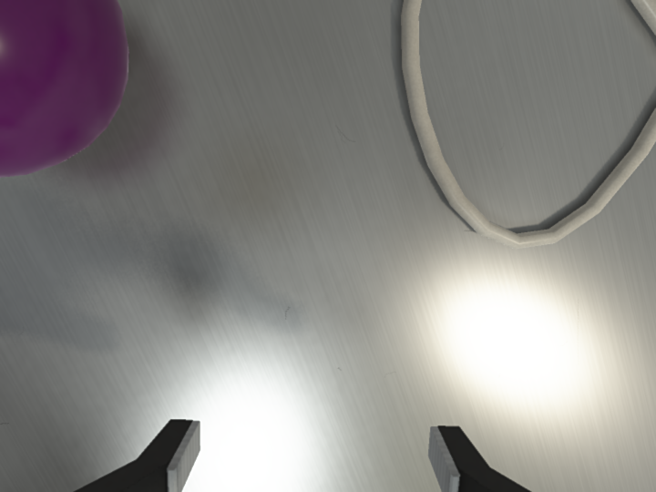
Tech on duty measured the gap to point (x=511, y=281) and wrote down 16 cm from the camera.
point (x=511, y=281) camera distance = 16 cm.
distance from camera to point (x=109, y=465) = 14.3 cm.
